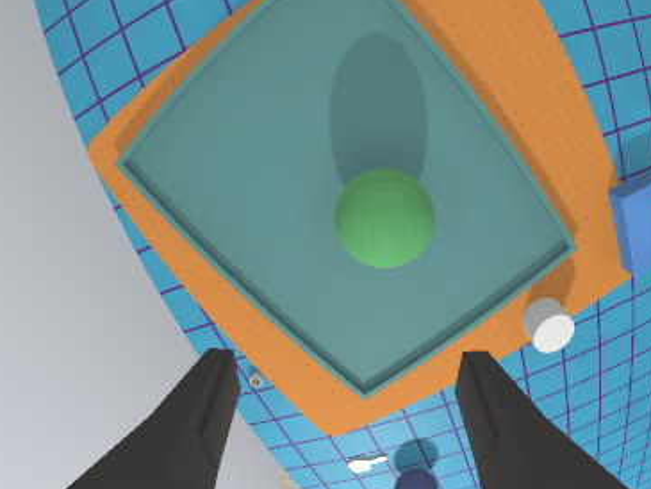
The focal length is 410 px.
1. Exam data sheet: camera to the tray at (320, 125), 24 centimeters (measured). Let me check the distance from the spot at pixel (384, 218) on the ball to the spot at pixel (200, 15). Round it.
17 centimeters.
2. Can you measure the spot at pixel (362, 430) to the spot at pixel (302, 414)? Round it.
6 centimeters.
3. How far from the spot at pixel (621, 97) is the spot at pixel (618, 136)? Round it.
3 centimeters.
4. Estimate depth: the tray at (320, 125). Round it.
24 centimeters.
